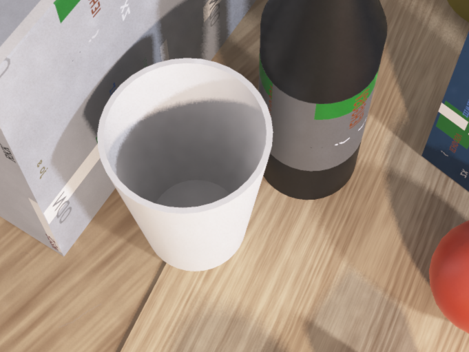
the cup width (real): 8.1 centimetres
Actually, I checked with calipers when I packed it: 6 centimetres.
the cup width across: 6 centimetres
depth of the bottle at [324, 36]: 30.6 centimetres
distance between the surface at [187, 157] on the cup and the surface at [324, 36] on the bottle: 10.9 centimetres
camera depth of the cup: 39.7 centimetres
